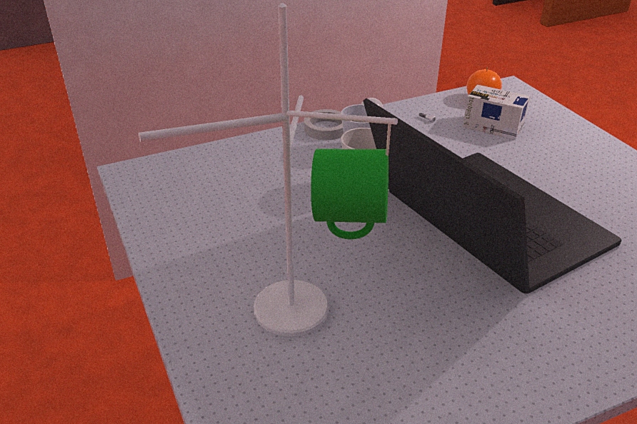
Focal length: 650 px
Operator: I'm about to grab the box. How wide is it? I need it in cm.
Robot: Close to 13.1 centimetres.
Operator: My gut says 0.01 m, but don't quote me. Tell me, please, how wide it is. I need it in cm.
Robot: Probably around 13.1 centimetres.
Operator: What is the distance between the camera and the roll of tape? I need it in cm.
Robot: 143 centimetres.
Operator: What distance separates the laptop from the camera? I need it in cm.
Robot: 96.9 centimetres.
